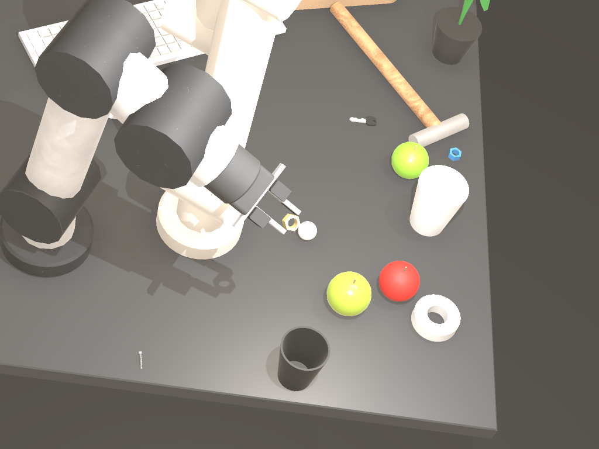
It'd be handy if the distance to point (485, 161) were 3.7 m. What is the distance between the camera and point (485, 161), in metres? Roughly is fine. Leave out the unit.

3.4

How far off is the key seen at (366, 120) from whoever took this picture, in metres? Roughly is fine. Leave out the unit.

2.1

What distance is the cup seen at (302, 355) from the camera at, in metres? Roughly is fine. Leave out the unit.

1.8

